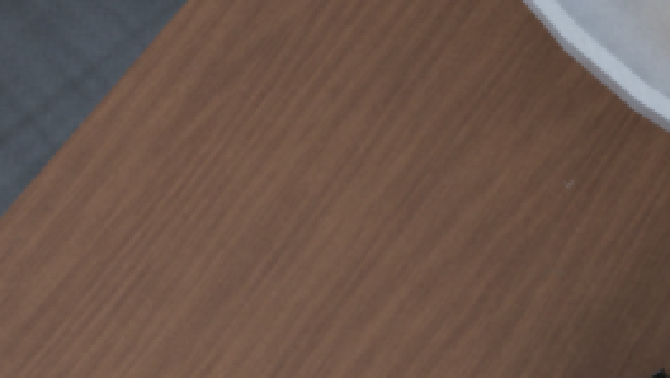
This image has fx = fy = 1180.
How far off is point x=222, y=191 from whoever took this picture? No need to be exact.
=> 22 cm
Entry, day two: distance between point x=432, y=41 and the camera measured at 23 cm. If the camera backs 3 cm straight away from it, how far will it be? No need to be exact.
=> 26 cm
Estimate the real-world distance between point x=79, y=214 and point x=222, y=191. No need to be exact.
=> 3 cm
